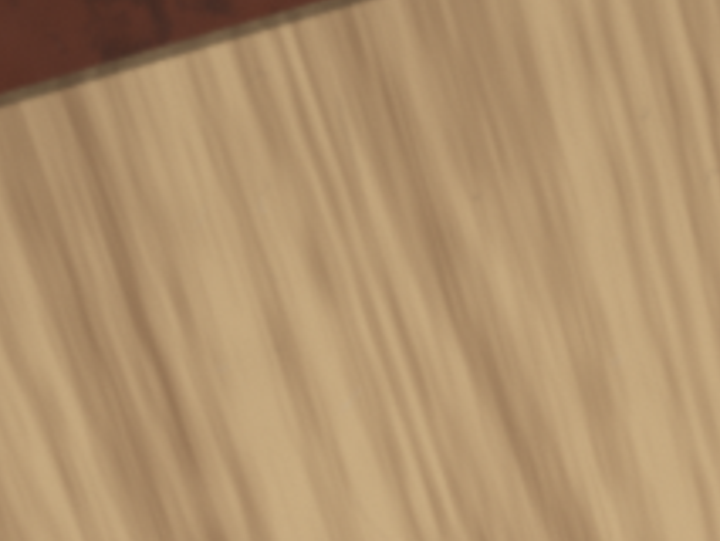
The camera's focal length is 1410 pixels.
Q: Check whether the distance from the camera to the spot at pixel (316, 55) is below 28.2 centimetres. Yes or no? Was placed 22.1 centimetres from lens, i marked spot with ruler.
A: yes
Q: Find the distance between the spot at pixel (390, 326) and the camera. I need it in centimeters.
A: approximately 22.9 centimetres
